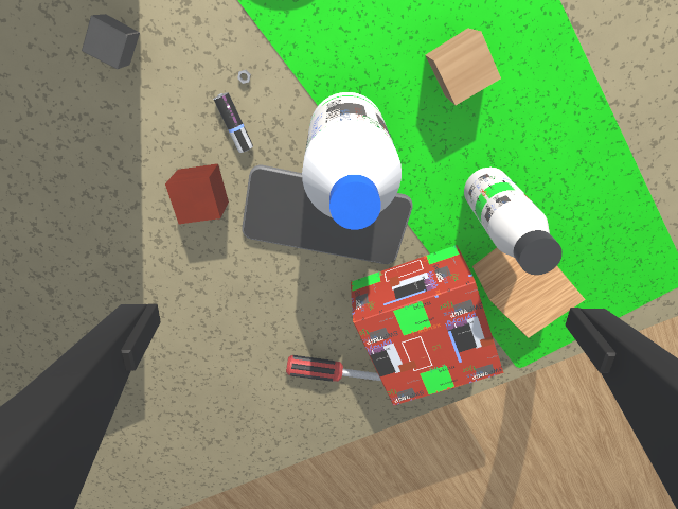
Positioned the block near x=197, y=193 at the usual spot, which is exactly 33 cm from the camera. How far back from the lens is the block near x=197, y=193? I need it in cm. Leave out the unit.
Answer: 33
